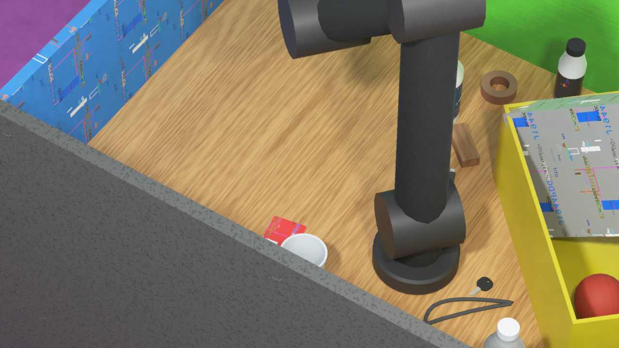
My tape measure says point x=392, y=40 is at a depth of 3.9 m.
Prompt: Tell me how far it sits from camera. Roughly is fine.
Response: 3.9 m

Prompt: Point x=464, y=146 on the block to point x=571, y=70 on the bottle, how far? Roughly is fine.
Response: 0.3 m

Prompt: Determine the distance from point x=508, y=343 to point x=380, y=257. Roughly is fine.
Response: 0.4 m

